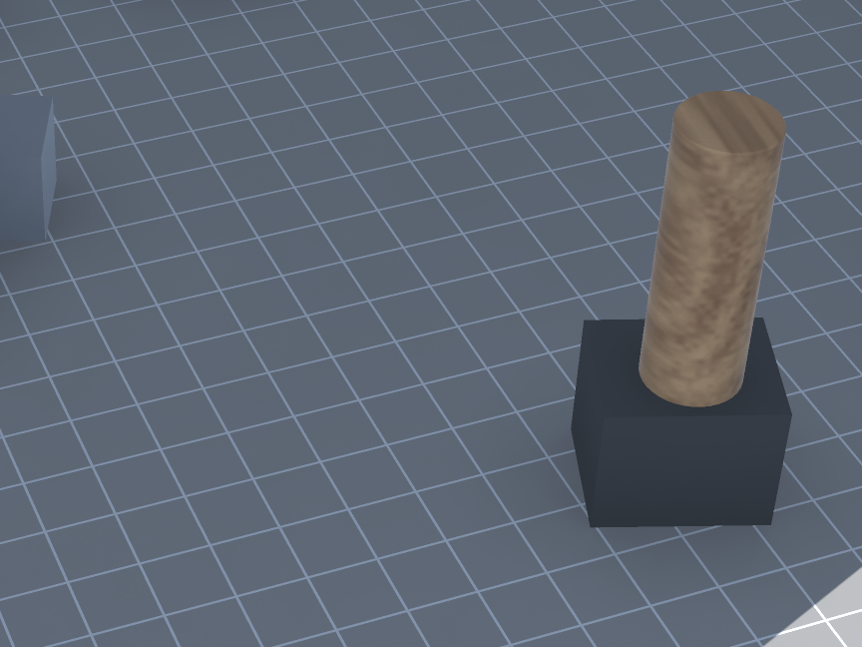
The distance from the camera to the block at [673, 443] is 716 millimeters.
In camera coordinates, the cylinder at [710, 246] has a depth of 676 millimeters.
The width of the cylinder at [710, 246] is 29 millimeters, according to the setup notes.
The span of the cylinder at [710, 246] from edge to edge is 29 millimeters.
